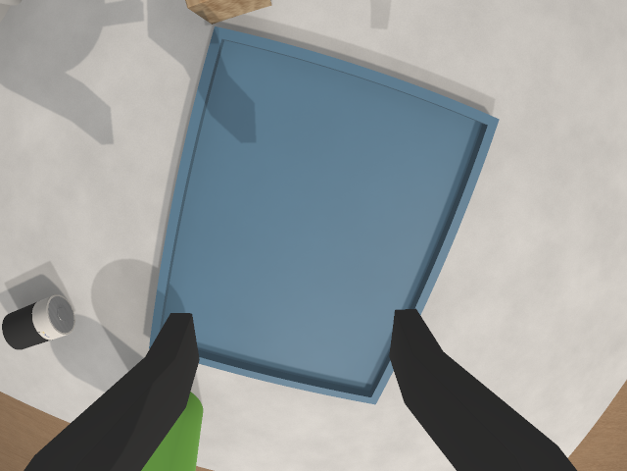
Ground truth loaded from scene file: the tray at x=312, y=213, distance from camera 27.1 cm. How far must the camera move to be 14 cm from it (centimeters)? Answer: 13.1
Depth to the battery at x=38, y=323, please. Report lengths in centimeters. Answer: 26.5
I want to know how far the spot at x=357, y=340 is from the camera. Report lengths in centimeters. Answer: 30.5
